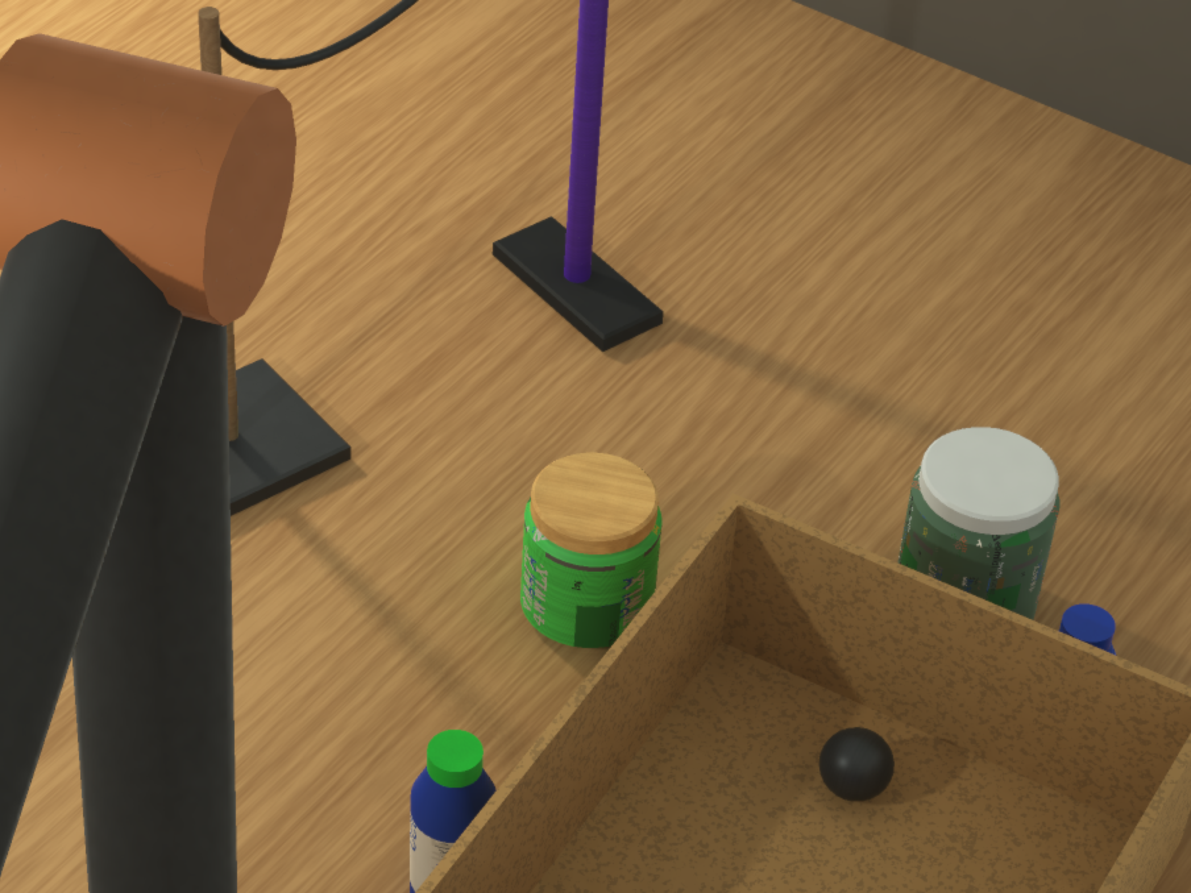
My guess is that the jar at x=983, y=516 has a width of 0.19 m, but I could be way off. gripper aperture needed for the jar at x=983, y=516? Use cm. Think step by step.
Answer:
Depth ≈ 170.1 cm
Opposite edges: (909, 499), (1053, 533)
Size in the image = √((1053 − 909)² + (533 − 499)²) = 148 px
Focal length ≈ 2890 px
True size = depth × size in the image ÷ focal length = 170.1 × 148 ÷ 2890 = 8.7 cm
